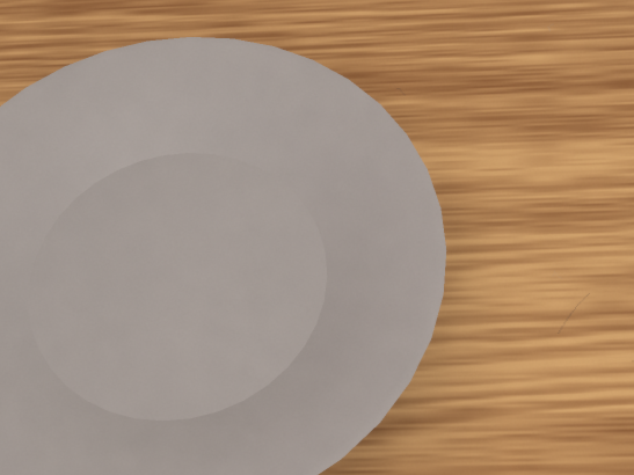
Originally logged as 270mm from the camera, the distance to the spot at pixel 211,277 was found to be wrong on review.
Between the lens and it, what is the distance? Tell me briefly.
It's about 368mm away.
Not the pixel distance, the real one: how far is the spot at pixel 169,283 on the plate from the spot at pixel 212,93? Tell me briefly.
Around 69mm, point to point.
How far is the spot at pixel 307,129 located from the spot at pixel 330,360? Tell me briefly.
Just about 83mm.
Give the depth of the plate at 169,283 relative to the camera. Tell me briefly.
It's about 368mm away.
